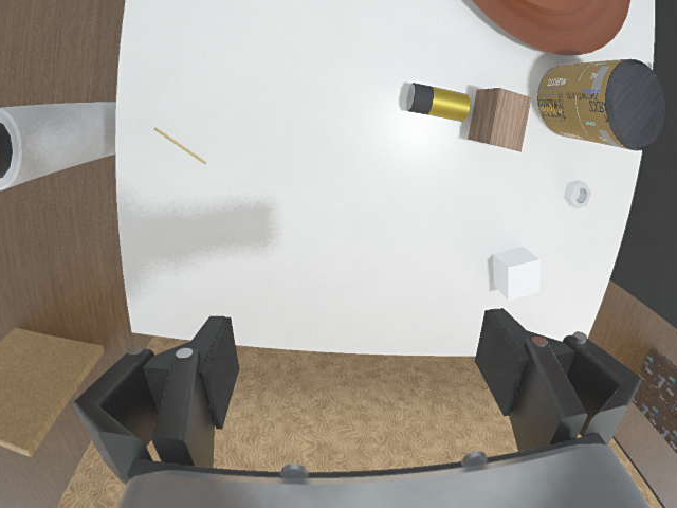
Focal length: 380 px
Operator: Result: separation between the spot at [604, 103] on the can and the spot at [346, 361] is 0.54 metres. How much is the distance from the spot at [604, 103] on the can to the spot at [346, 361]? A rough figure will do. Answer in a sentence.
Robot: The spot at [604, 103] on the can and the spot at [346, 361] are 0.54 metres apart.
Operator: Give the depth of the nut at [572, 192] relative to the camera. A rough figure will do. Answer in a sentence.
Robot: The distance between the lens and the nut at [572, 192] is 0.45 metres.
